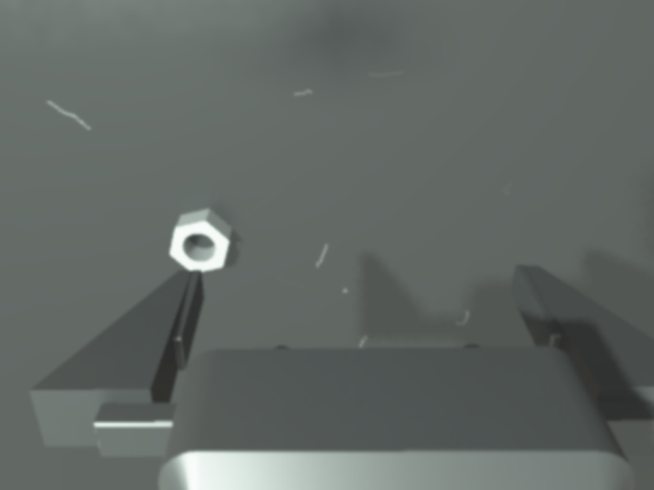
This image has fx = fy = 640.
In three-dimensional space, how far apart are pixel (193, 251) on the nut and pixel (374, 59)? 12.8 cm
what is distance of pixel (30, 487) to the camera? 40.6 cm
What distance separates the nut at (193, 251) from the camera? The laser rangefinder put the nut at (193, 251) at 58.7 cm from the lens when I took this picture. 58.7 cm
